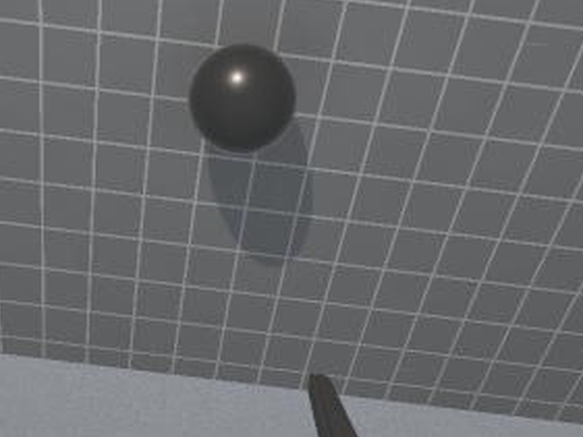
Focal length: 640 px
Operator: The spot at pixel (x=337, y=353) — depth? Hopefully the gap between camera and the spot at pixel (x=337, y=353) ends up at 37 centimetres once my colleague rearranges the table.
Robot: Relative to the camera, the spot at pixel (x=337, y=353) sits at a depth of 45.9 centimetres.
